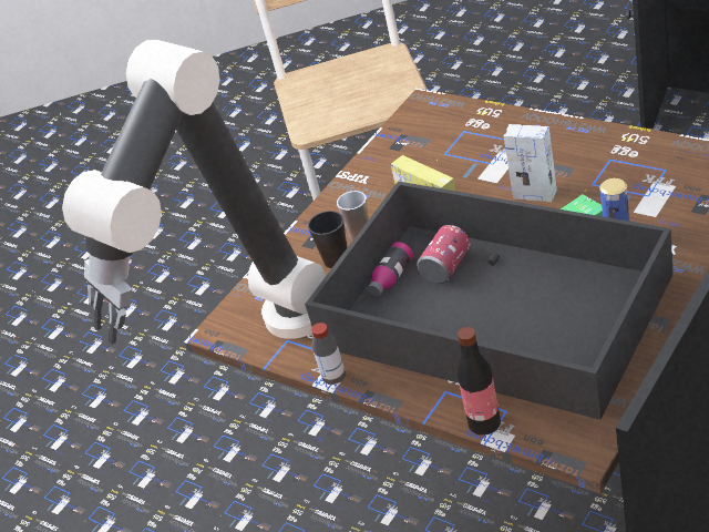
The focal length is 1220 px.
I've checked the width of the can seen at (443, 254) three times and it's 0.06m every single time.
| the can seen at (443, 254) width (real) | 0.06m |
